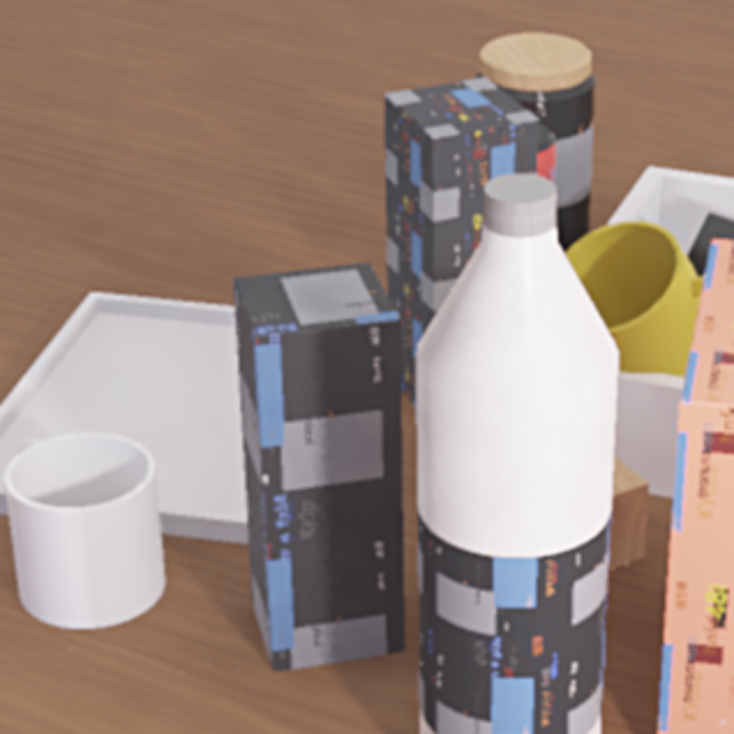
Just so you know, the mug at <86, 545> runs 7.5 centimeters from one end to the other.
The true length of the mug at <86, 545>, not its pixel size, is 7.5 centimeters.
